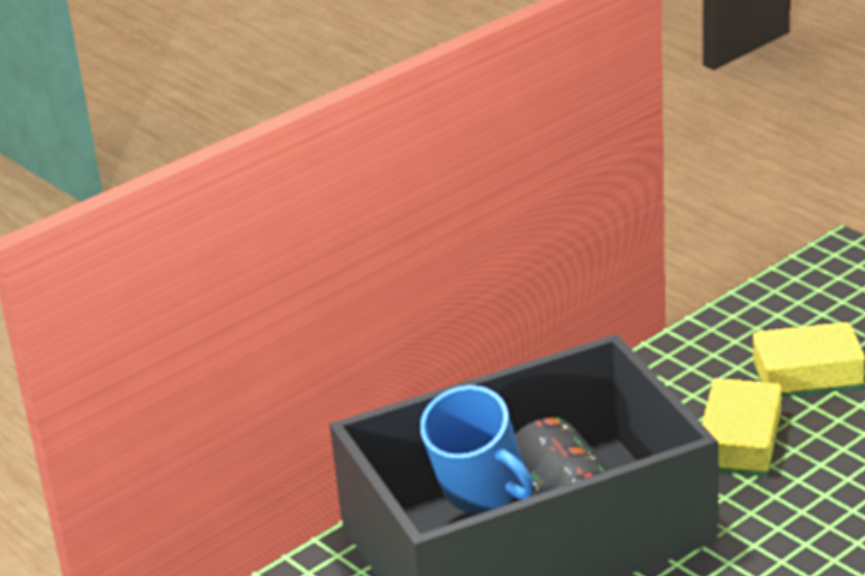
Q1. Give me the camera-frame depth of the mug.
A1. Maybe 1.99 m.

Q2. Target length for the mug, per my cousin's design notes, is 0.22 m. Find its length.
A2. About 0.11 m.

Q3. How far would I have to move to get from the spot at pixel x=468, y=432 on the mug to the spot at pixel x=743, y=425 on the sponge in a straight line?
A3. Estimated: 0.28 m.

